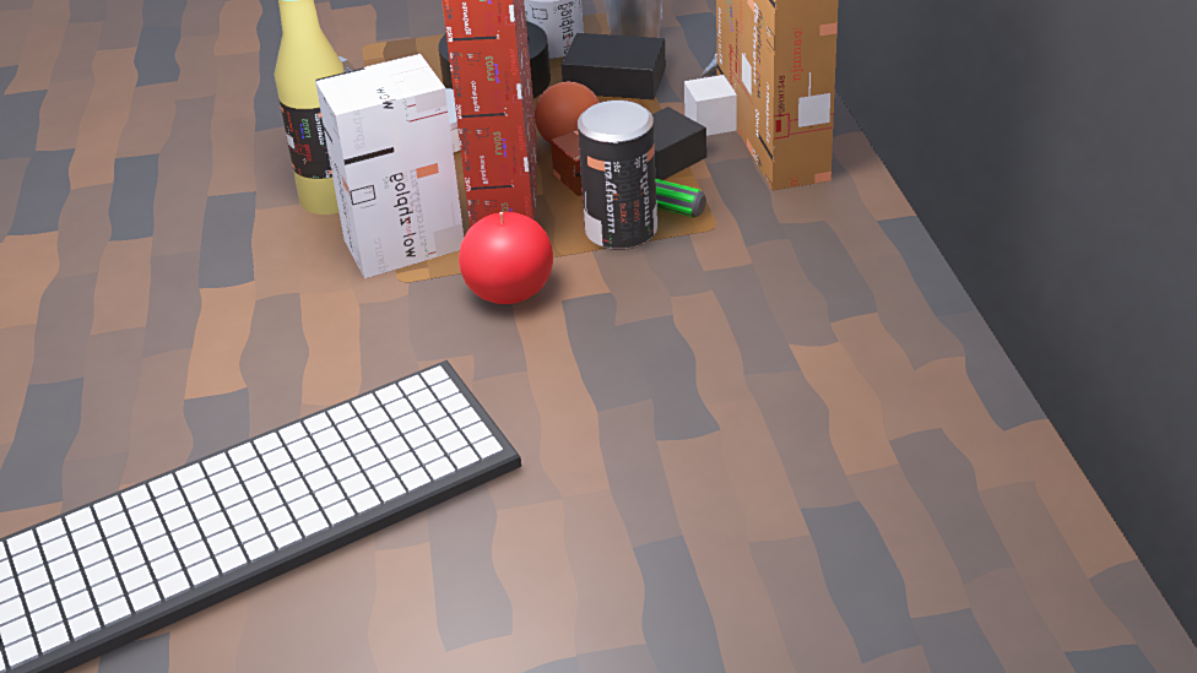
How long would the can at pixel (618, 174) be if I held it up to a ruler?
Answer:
0.13 meters.
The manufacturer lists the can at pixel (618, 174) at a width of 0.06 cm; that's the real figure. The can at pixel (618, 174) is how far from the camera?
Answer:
1.24 meters.
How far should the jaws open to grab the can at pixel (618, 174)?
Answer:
About 0.06 meters, going by the photo. Is 0.06 cm a typo?
